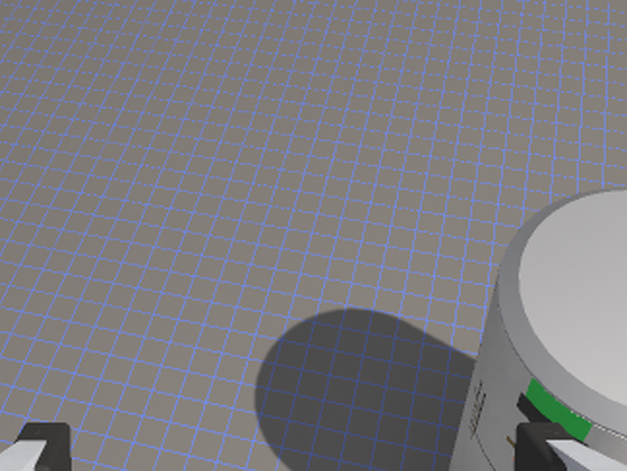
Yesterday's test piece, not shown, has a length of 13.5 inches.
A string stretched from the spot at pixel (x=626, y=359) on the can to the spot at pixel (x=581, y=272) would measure 0.9 inches.
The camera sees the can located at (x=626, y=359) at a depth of 7.6 inches.
